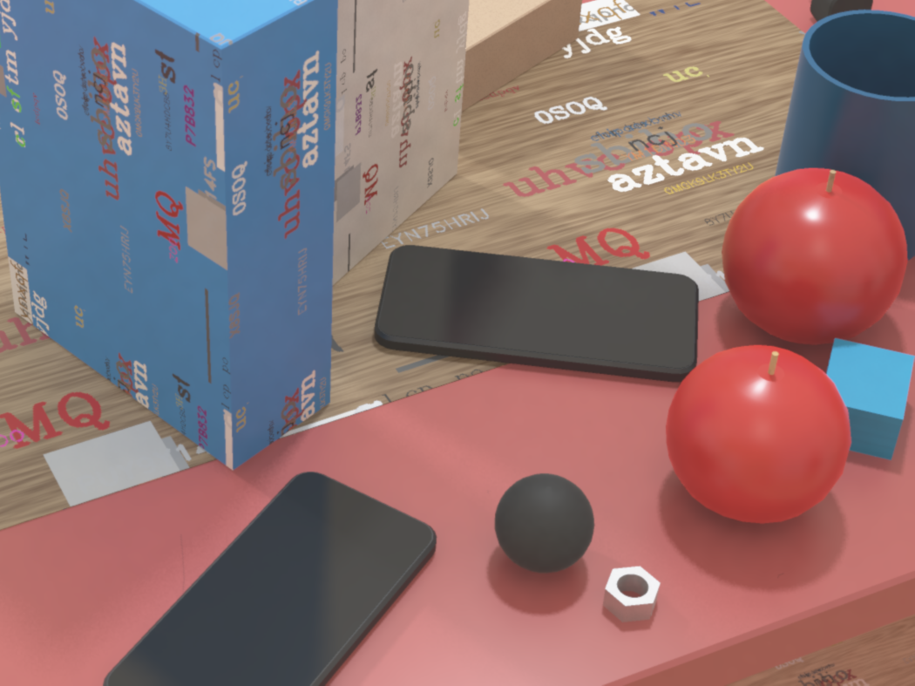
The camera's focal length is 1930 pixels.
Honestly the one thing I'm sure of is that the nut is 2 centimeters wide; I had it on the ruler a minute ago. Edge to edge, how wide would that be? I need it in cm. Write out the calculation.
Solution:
Real size ≈ 2.0 cm (from the question)
No estimate is needed, so the answer is 2.0 cm.
